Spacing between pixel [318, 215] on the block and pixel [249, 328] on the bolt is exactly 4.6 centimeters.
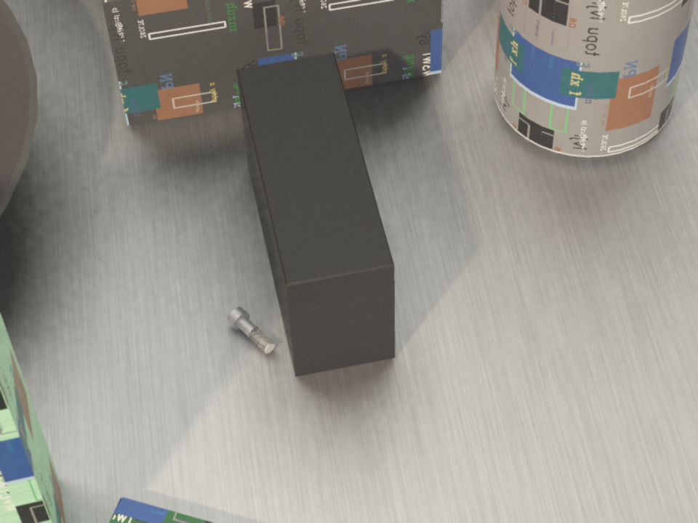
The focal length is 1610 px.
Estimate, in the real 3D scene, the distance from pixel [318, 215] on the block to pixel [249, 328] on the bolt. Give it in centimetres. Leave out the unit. 4.6
